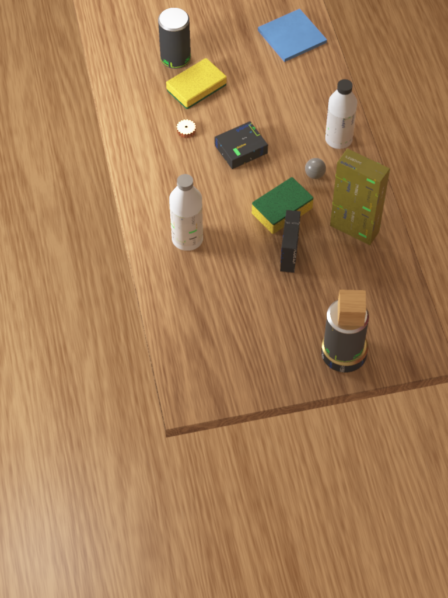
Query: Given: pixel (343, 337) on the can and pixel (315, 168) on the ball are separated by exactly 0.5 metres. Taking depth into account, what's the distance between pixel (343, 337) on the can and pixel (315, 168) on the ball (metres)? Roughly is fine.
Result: It comes to 0.5 metres.
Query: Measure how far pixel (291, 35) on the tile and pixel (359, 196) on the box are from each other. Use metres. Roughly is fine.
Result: 0.6 metres
